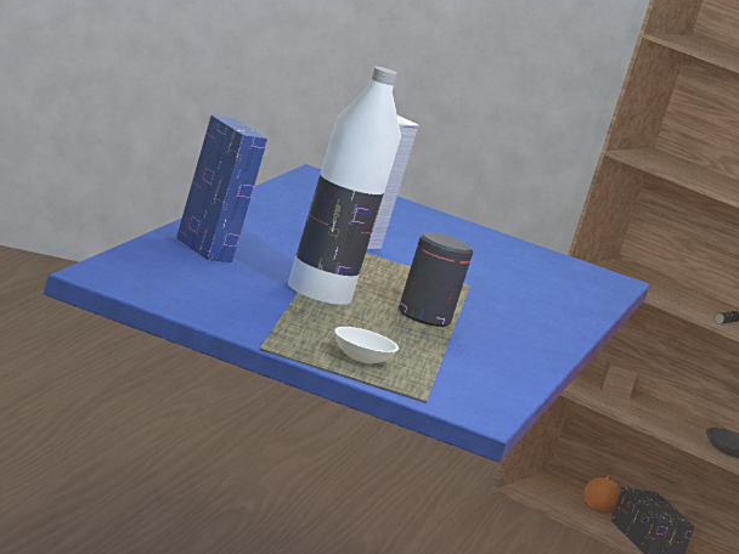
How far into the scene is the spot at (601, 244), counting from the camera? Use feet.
about 16.3 feet
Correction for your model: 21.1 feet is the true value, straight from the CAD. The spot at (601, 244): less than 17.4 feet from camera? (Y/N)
N
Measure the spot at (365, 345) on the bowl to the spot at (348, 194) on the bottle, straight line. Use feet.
about 1 foot
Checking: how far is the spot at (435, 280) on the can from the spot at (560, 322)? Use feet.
about 1.4 feet
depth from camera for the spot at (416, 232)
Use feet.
about 16.5 feet
